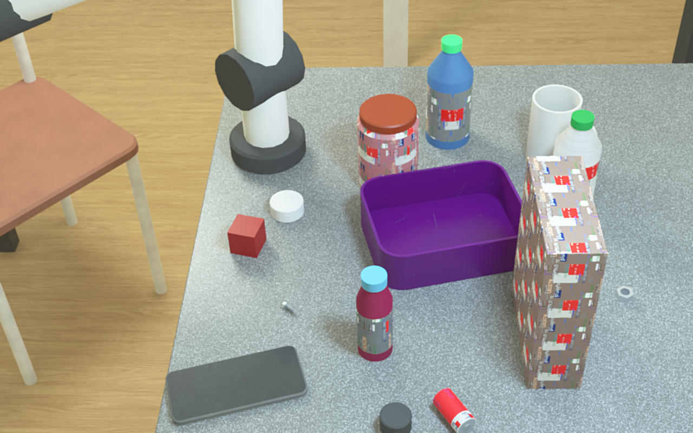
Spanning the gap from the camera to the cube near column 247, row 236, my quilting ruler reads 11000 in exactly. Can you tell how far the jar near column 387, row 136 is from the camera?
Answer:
52.5 in
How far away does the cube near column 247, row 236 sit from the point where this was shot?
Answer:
About 51.4 in, going by the photo. Is 11000 in a typo?
